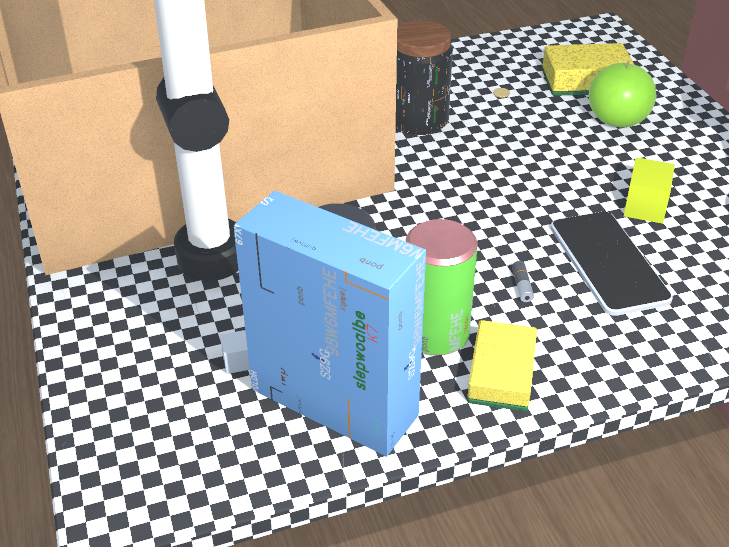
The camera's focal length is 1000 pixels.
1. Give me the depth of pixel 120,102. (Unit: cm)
~96.4 cm
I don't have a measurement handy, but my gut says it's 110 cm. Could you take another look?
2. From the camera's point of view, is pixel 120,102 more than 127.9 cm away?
nope
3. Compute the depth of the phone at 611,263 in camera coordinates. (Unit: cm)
~105.4 cm
